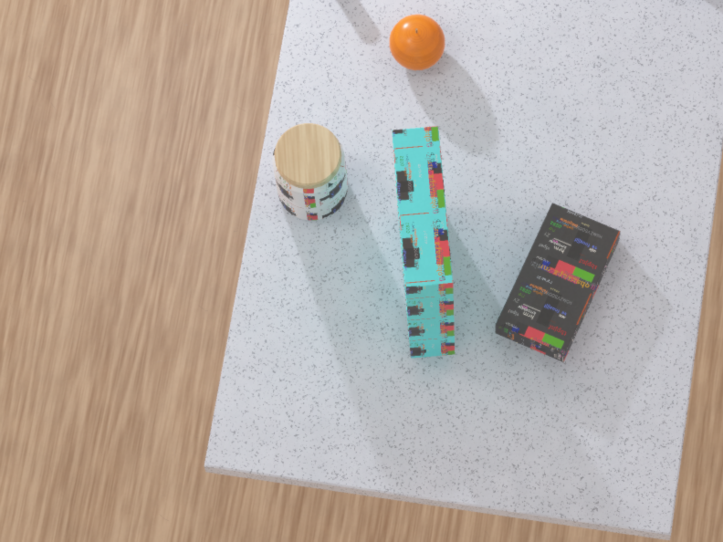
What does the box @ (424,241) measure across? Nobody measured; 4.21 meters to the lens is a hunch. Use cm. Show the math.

Distance from the camera ≈ 363.5 cm
Opposite edges: (401, 244), (448, 240)
Span in pixels = √((448 − 401)² + (244 − 240)²) = 47 px
Focal length ≈ 3230 px
Real span = distance from the camera × span in pixels ÷ focal length = 363.5 × 47 ÷ 3230 = 5.3 cm
